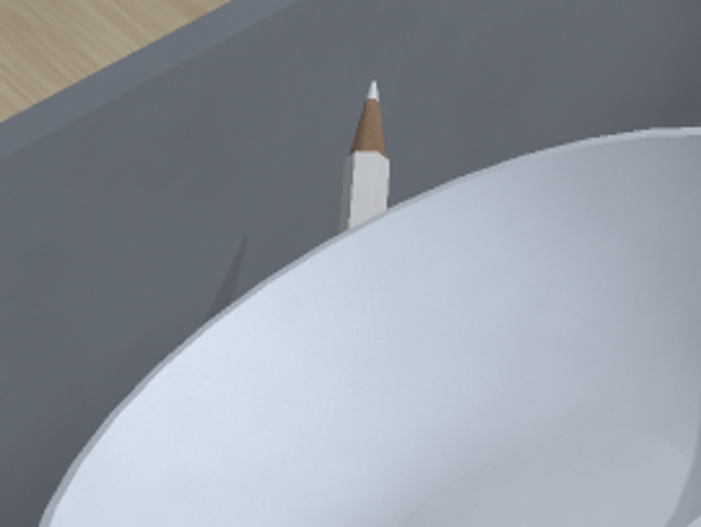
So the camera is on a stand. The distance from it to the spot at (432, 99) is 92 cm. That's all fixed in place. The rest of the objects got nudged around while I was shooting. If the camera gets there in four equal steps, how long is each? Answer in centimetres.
23 cm
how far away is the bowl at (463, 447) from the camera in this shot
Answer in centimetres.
77 cm
